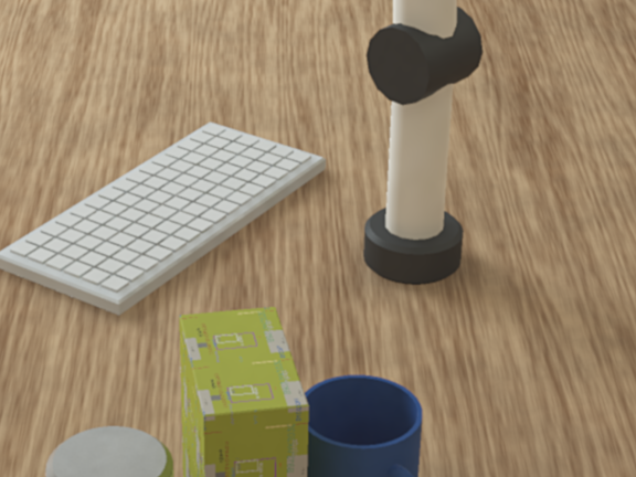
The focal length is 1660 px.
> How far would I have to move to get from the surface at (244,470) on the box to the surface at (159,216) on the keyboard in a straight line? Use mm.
504 millimeters
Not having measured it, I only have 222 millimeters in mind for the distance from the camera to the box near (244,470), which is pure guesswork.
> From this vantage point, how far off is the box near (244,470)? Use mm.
931 millimeters
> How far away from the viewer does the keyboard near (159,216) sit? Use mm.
1403 millimeters
